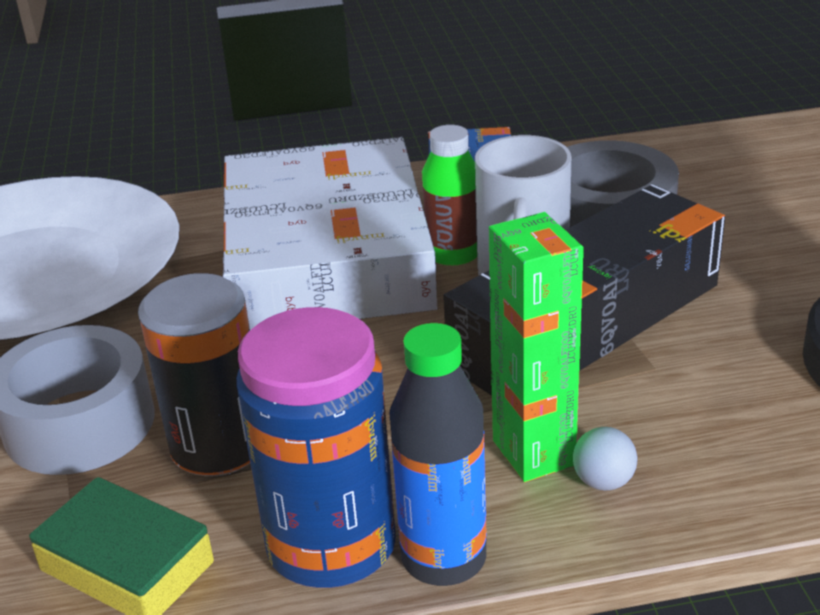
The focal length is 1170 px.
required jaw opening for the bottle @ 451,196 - 42mm.
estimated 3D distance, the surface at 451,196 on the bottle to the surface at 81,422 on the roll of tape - 342mm.
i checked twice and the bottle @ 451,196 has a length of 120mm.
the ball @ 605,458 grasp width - 40mm.
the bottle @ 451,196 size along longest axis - 120mm.
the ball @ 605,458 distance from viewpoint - 748mm.
